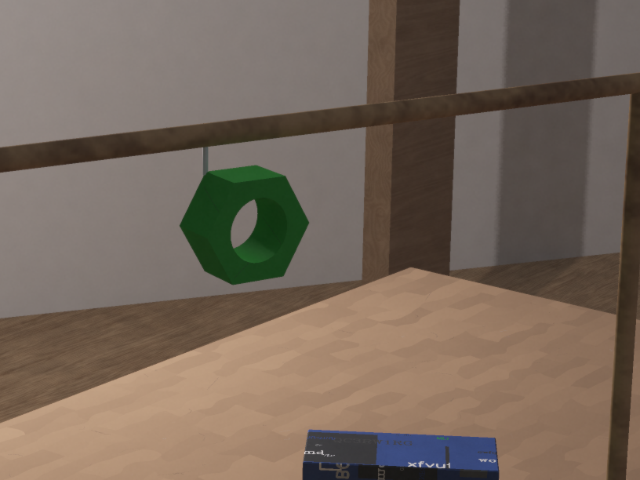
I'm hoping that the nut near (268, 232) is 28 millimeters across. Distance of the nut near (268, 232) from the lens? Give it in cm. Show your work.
True size: about 3.6 cm
Opposite edges: (193, 198), (296, 248)
Apparent size = sqrt((296 - 193)^2 + (248 - 198)^2) = 114 px
Focal length: about 1770 px
Distance = focal length * true size / apparent size = 1770 * 3.6 / 114 = 55.9 cm
